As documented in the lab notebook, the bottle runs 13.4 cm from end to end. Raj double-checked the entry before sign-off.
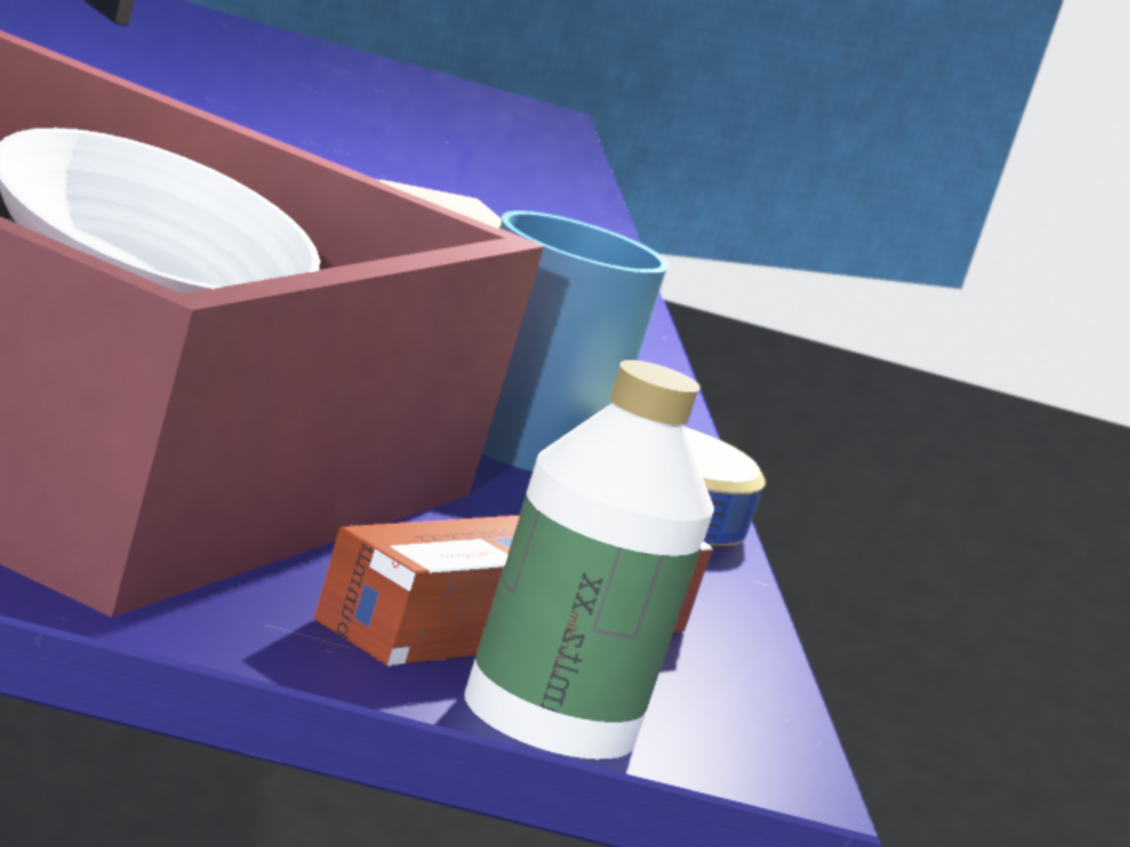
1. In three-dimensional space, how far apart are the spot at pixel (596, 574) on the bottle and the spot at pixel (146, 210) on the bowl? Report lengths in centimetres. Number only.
29.8
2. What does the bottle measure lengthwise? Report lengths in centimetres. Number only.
13.4
